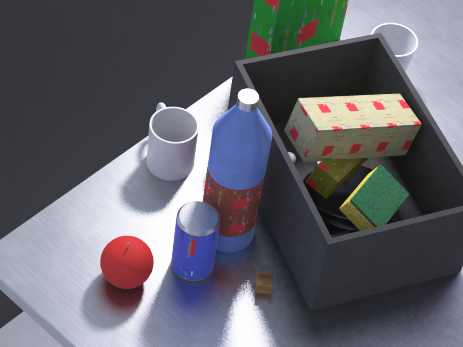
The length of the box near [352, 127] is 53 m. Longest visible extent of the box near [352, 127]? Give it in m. About 0.21 m, going by the photo. Is 53 m a typo?
